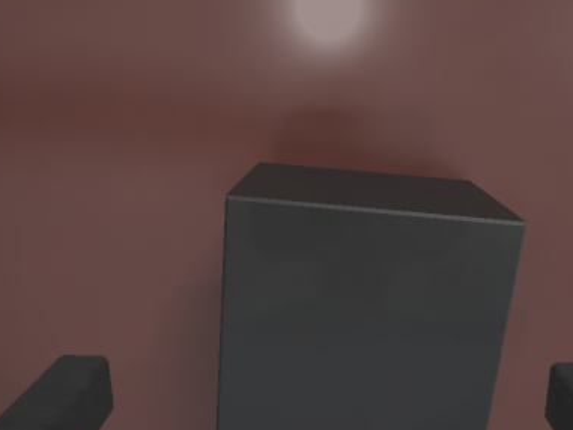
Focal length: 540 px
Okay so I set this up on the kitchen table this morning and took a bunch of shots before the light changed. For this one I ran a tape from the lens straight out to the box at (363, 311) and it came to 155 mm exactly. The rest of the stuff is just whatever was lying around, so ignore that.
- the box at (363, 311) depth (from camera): 155 mm
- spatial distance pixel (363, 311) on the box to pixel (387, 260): 17 mm
